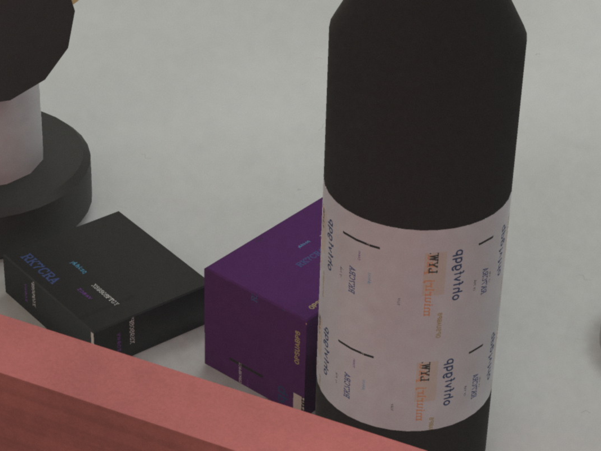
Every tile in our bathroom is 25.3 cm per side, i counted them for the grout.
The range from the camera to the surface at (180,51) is 129.6 cm.
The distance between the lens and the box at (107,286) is 100.6 cm.
